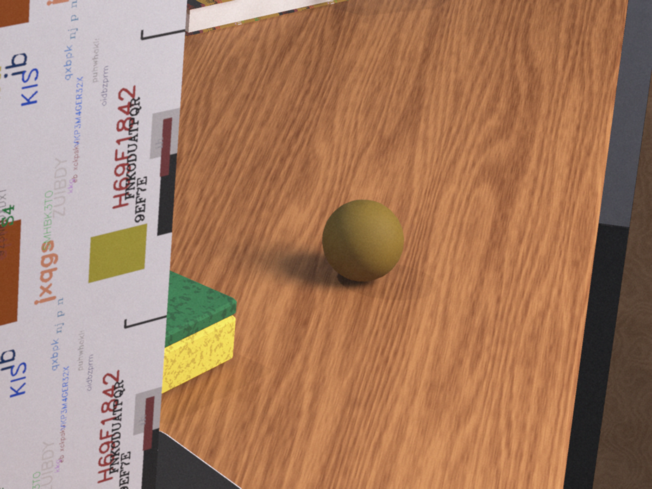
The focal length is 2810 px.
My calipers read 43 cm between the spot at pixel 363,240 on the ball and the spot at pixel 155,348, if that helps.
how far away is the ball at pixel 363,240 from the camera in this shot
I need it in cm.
The camera is 134.7 cm from the ball at pixel 363,240.

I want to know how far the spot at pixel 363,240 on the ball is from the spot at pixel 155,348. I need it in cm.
Straight line: 43 cm.

